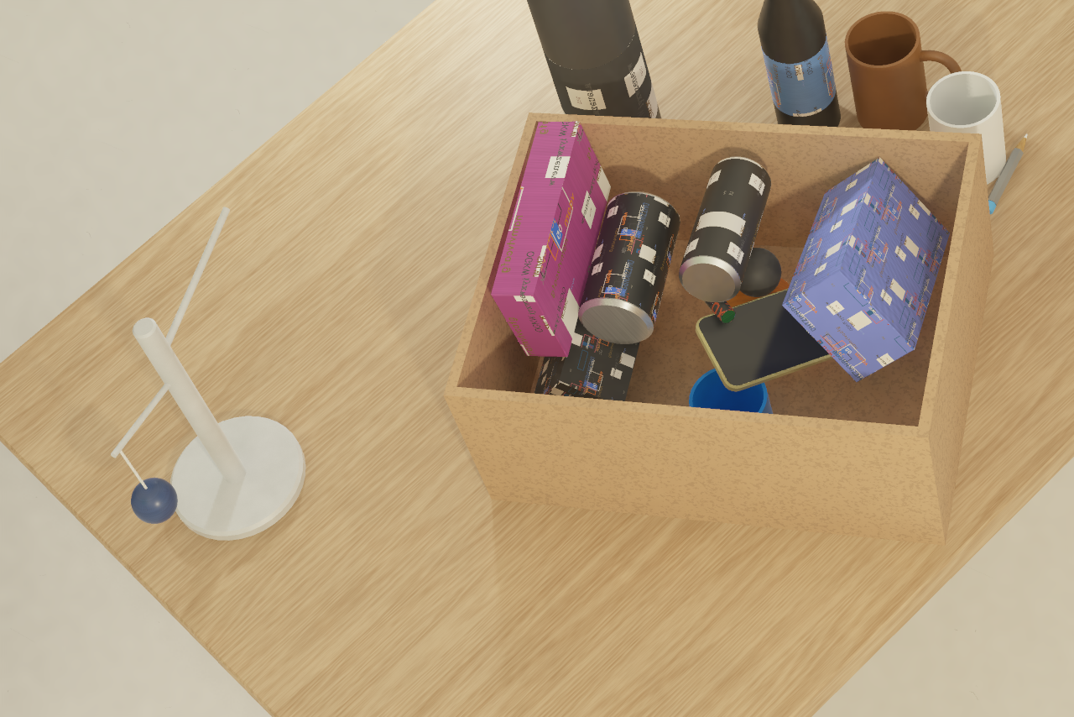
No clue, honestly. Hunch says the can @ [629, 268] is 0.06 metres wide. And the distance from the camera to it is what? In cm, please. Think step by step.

Physical size ≈ 6.5 cm
Endpoints: (593, 258), (666, 277)
Apparent size = √((666 − 593)² + (277 − 258)²) = 75 px
Focal length ≈ 2340 px
Depth = focal length × physical size / apparent size = 2340 × 6.5 / 75 = 202.8 cm
